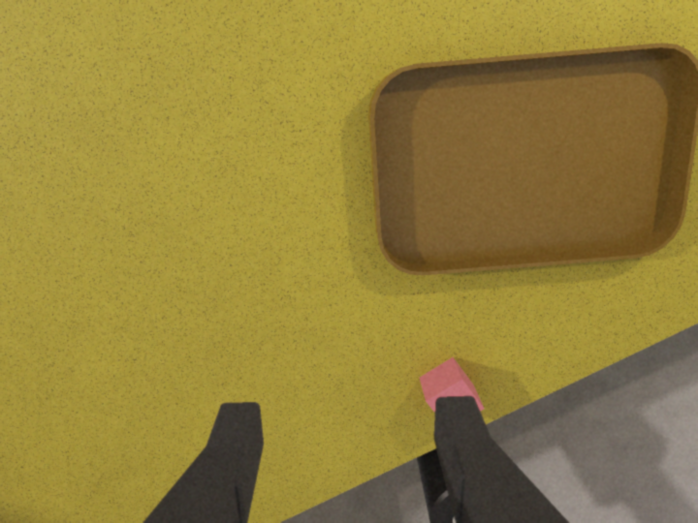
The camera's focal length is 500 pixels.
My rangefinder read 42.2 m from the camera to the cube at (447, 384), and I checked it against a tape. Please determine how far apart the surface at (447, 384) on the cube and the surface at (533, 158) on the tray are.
19.8cm
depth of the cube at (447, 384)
About 42.2cm, going by the photo. Is 42.2 m a typo?
